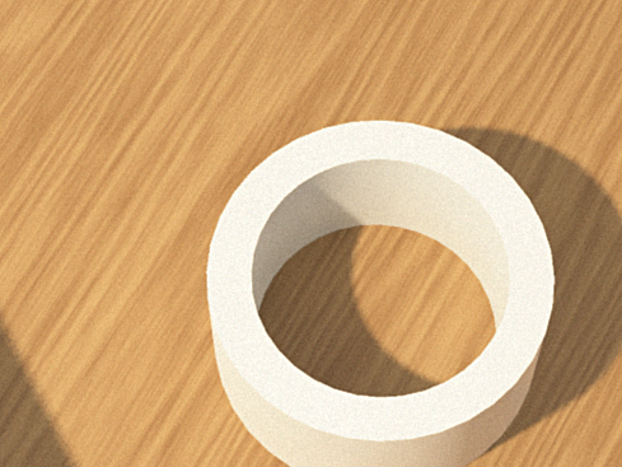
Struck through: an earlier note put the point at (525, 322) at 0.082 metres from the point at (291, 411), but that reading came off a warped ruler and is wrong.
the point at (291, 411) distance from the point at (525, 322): 0.073 metres
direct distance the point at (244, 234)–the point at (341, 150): 0.04 metres
